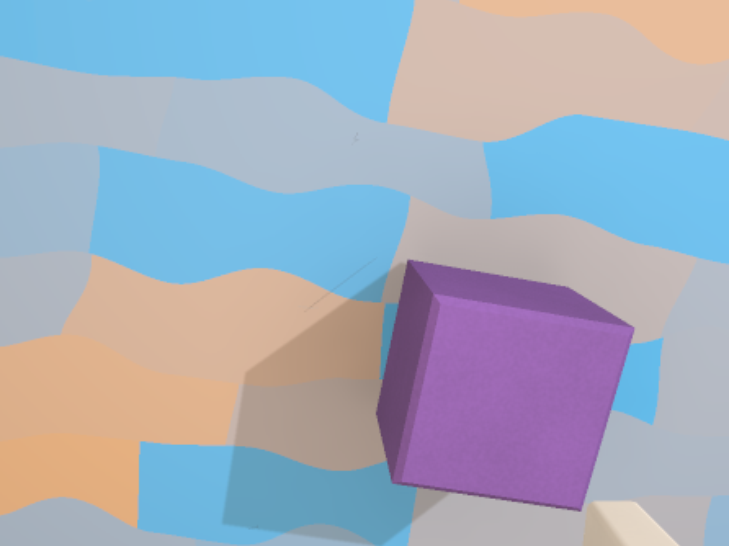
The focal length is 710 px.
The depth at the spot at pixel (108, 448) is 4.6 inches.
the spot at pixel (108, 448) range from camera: 4.6 inches
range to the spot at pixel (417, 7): 4.2 inches
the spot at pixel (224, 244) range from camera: 4.4 inches
